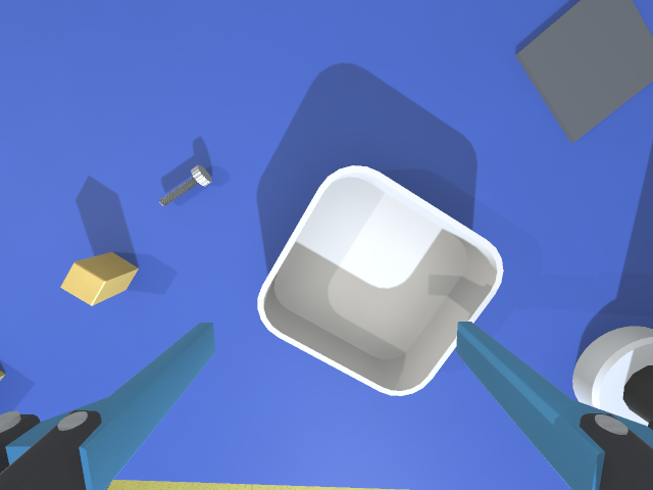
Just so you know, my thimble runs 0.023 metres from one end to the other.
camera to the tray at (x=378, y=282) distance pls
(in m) 0.213 metres or so.
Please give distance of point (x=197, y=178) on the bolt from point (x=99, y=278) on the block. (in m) approx 0.094 metres
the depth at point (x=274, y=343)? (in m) 0.226 metres from the camera.
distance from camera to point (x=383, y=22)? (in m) I'd say 0.183 metres.
